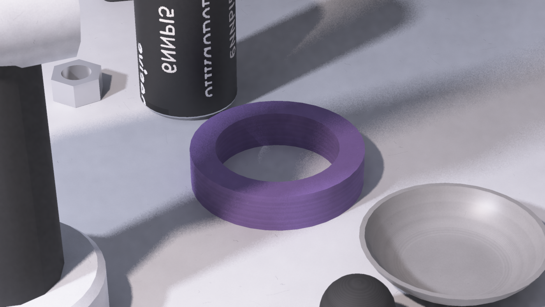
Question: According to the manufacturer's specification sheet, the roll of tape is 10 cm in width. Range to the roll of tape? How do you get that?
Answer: True size ≈ 10.0 cm, as given
Edge pixels: (190, 165), (364, 165)
Size in the image = 364 - 190 = 174 px
Focal length ≈ 1280 px
Distance from the camera = focal length · true size / size in the image = 1280 · 10.0 / 174 = 73.6 cm
